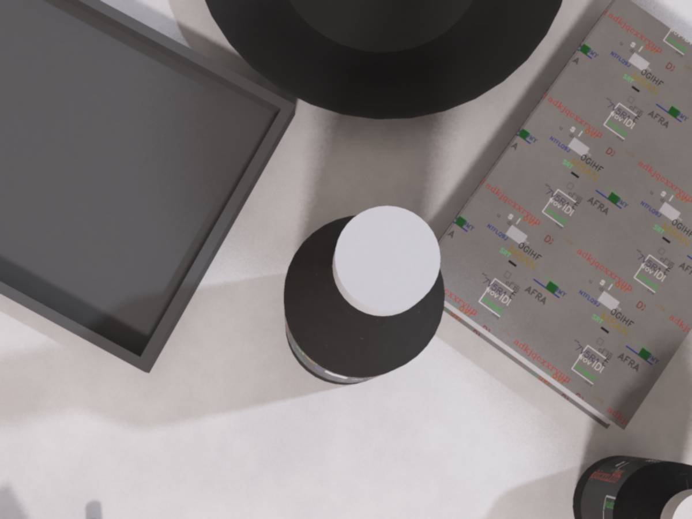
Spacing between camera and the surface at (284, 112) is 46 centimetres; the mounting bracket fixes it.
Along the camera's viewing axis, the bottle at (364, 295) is 26 centimetres out.
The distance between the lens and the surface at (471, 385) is 46 centimetres.
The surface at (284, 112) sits 46 centimetres from the camera.
